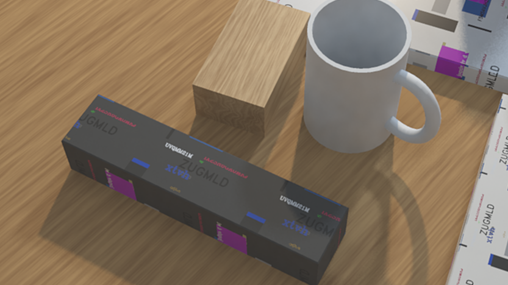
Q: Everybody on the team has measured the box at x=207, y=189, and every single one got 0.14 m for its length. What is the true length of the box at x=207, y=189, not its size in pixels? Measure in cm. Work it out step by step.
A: True size ~ 14.0 cm (from the question)
Answer: 14.0 cm
